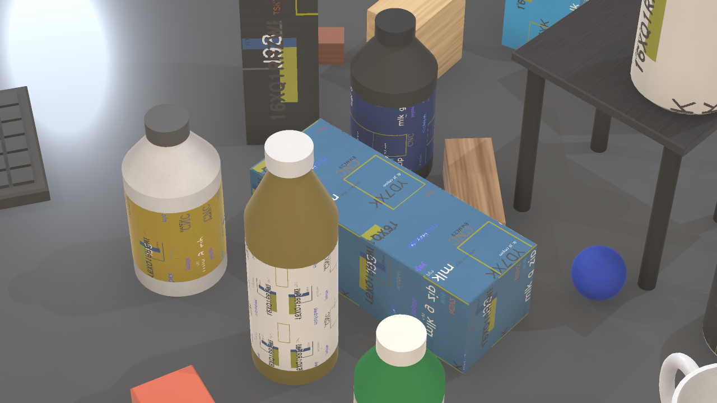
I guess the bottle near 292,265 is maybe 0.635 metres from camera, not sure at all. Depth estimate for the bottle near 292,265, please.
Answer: About 0.972 metres
